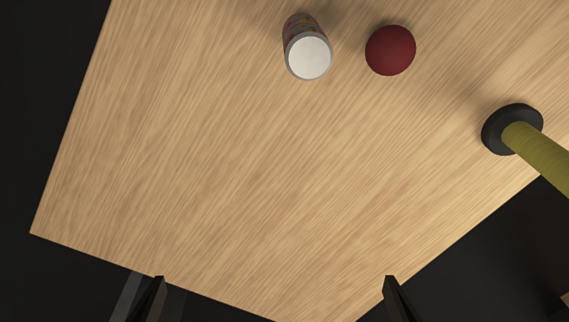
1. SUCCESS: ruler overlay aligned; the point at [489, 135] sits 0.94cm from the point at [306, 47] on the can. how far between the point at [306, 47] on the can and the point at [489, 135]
Roughly 37.6cm. The 0.94cm figure must have the wrong number or unit.
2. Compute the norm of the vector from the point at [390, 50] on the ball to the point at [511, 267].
Just about 218.8cm.
